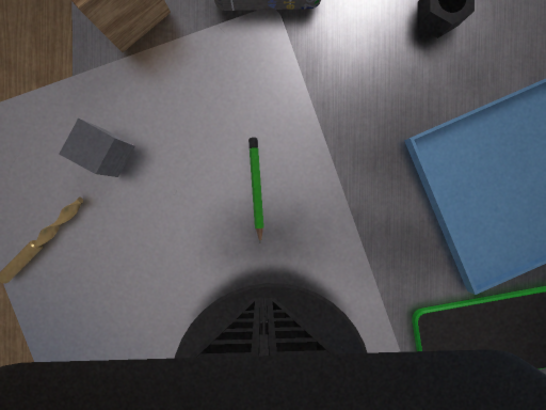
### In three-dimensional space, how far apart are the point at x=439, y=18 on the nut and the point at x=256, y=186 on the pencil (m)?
0.215 m.

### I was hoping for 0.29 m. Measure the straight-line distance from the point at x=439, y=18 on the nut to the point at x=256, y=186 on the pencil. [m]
0.215 m.

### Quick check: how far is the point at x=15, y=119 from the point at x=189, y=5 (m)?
0.189 m.

